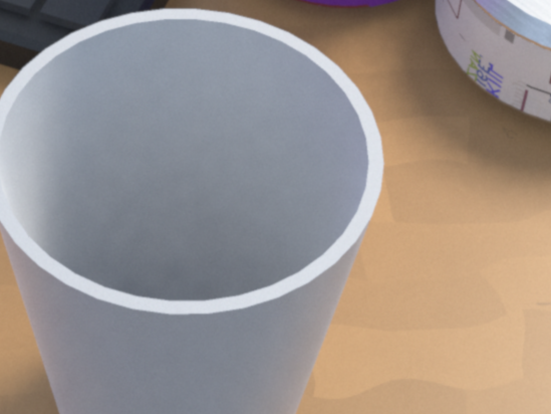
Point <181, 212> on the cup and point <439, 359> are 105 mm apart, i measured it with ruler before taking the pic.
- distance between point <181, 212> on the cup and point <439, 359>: 105 mm
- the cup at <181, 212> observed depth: 598 mm
